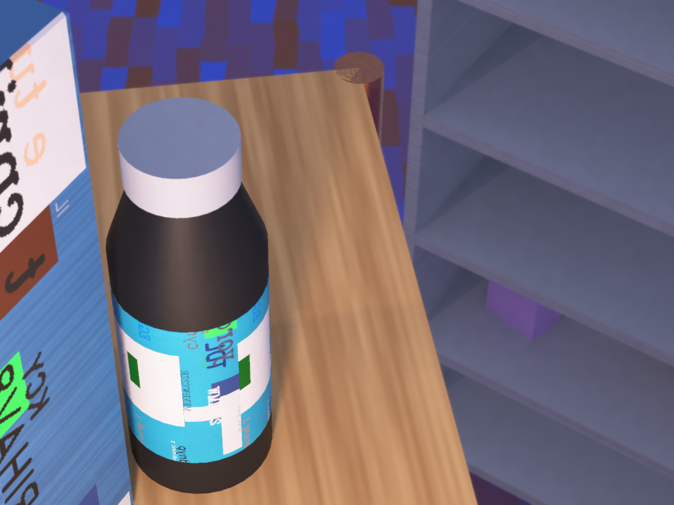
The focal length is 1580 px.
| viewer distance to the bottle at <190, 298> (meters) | 0.398 |
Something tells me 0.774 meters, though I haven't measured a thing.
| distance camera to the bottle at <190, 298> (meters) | 0.398 |
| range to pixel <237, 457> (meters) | 0.451 |
